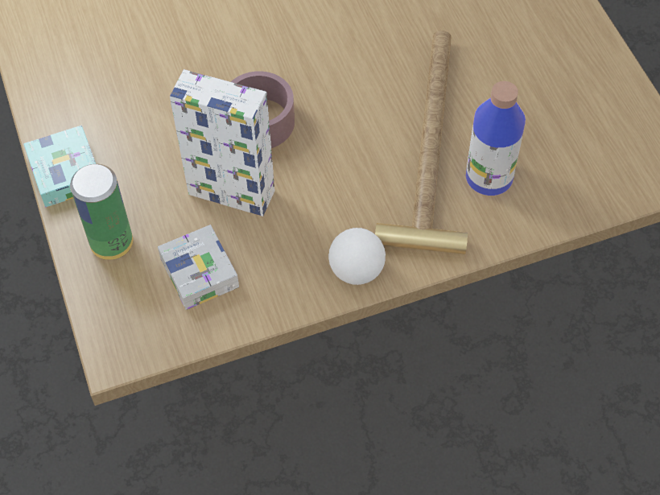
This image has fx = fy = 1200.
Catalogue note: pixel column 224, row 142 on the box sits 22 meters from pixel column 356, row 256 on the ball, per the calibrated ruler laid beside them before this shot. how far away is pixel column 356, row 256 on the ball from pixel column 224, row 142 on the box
It looks closer to 0.2 meters, so I'd double-check that 22 meters.
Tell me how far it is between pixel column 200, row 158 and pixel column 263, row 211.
0.11 meters
